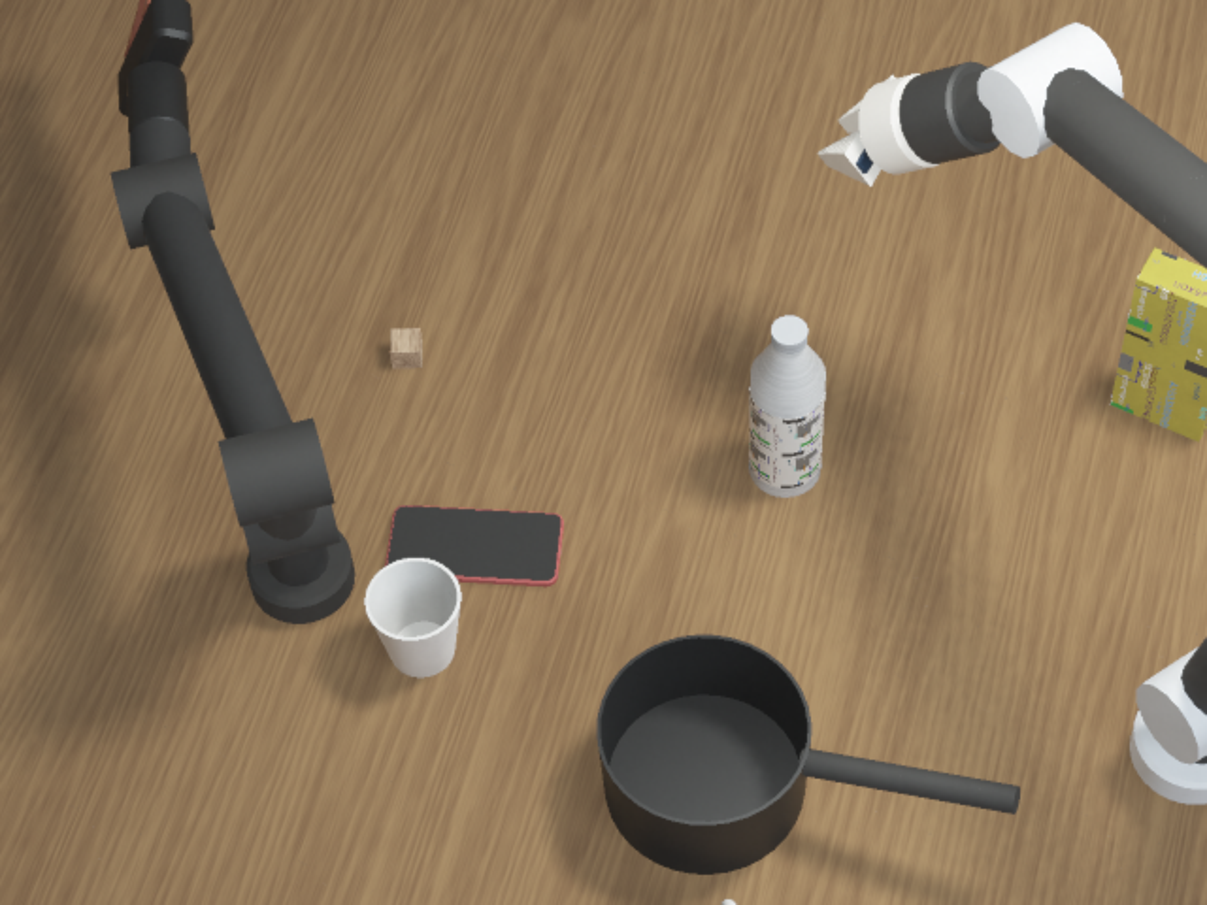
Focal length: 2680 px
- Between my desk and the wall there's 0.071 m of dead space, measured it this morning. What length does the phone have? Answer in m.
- 0.15 m
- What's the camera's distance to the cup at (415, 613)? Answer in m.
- 2.27 m
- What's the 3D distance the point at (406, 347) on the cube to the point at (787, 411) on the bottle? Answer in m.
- 0.38 m
